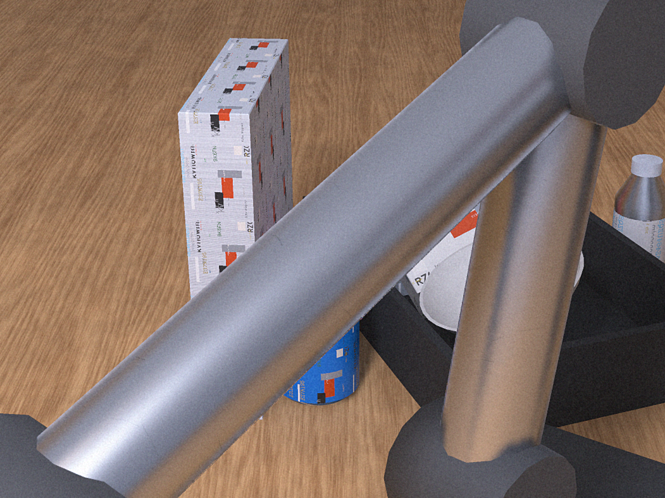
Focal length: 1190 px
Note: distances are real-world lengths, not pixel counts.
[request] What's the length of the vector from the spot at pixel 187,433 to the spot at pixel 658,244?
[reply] 84 centimeters
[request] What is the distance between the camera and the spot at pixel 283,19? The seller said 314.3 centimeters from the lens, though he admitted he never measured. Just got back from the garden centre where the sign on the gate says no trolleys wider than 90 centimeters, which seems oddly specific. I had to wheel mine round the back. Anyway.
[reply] 222.7 centimeters
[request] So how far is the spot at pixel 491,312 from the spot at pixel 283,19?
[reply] 171.8 centimeters
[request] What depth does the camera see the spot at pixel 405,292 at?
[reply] 119.7 centimeters
